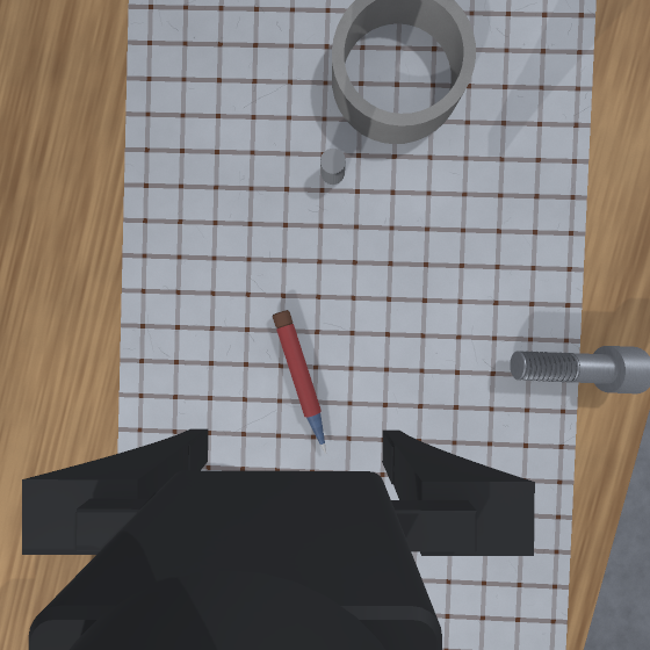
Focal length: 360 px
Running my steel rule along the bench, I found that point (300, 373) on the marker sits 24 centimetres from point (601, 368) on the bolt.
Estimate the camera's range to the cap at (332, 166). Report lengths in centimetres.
29 centimetres
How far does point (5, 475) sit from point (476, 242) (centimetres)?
47.2 centimetres
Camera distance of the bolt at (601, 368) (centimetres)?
28.3 centimetres
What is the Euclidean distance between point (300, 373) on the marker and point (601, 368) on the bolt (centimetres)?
24 centimetres
